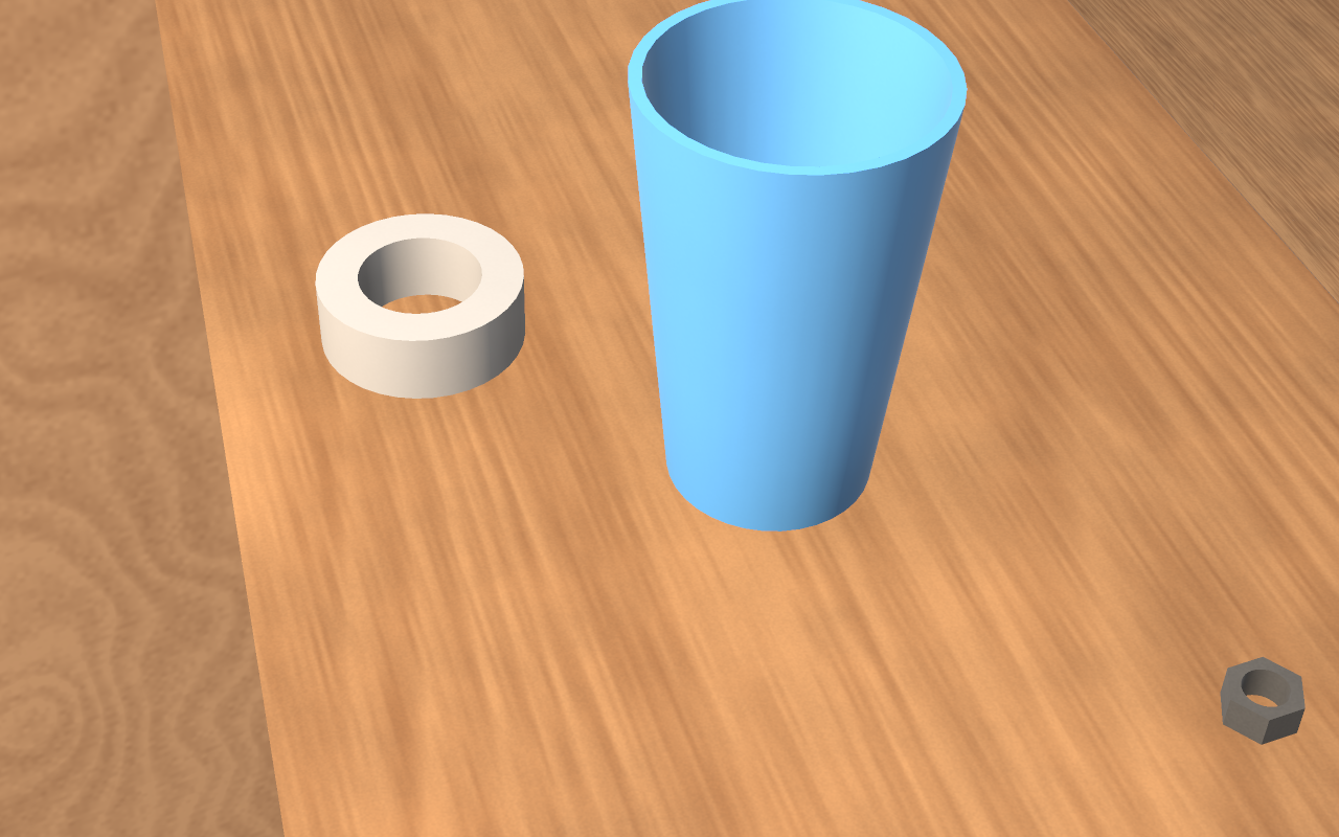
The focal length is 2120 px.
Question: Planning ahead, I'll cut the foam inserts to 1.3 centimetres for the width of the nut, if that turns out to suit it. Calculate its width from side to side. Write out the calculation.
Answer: Depth ~ 46.1 cm
Opposite edges: (1224, 681), (1300, 720)
Apparent size = sqrt((1300 - 1224)**2 + (720 - 681)**2) = 85 px
Physical size = depth * apparent size / focal length = 46.1 * 85 / 2120 = 1.8 cm
